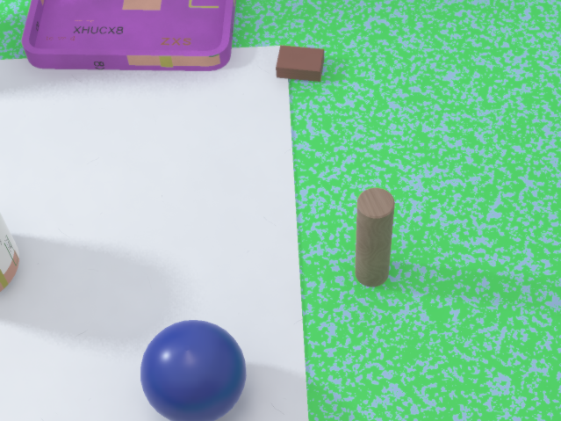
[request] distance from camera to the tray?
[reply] I'd say 841 mm.
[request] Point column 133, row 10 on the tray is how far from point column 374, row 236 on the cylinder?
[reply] It comes to 339 mm.
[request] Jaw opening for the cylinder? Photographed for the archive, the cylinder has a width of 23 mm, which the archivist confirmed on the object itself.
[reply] 23 mm
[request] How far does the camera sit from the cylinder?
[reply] The depth is 662 mm.
